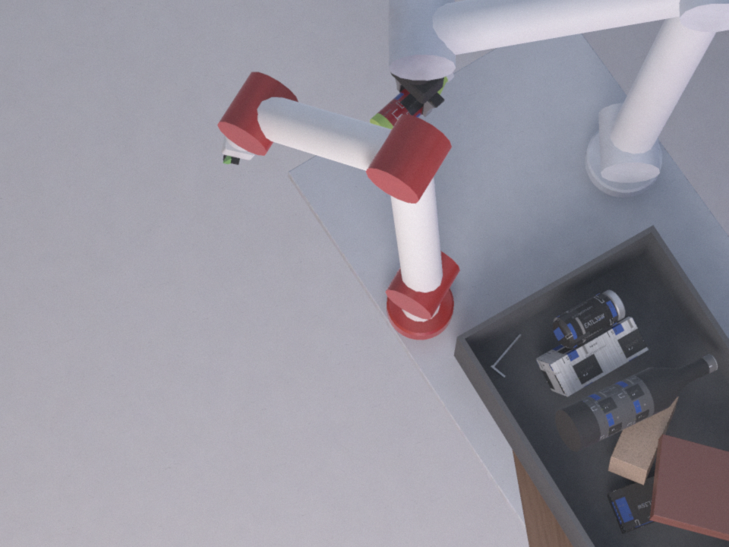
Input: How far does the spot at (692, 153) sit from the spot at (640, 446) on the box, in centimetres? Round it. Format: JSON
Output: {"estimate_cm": 130}
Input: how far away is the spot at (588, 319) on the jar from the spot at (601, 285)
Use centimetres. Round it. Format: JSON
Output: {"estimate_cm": 18}
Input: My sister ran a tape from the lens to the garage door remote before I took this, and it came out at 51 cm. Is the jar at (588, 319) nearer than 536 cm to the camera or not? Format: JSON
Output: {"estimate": true}
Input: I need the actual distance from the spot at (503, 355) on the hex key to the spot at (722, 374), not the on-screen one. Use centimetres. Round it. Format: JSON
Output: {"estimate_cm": 39}
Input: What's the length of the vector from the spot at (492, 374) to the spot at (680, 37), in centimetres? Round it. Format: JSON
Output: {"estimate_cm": 78}
